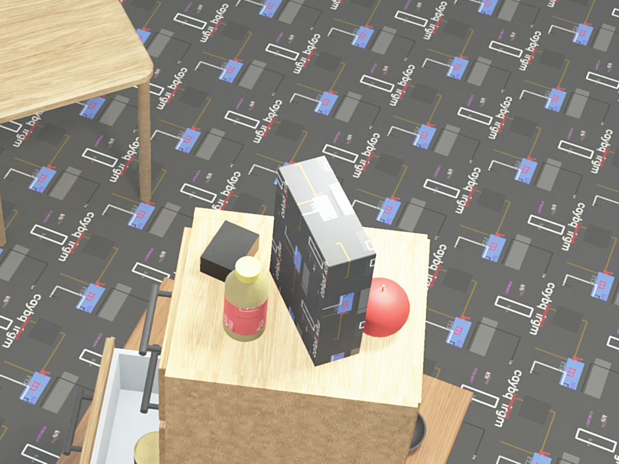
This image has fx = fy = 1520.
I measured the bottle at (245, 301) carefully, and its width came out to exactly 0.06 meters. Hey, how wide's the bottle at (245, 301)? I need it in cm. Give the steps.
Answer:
Actual size = 6.0 cm (your figure)
So the width is 6.0 cm.
